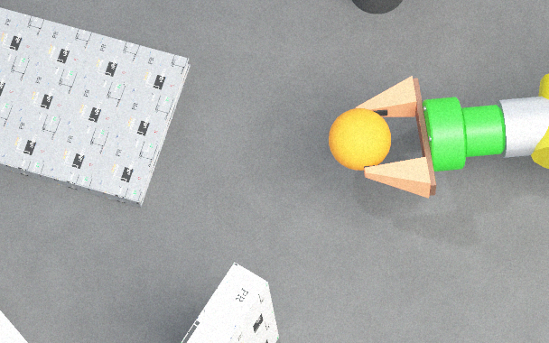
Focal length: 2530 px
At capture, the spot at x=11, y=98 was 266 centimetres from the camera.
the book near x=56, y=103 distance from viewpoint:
266 centimetres
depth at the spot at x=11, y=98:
266 centimetres
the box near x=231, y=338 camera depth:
238 centimetres
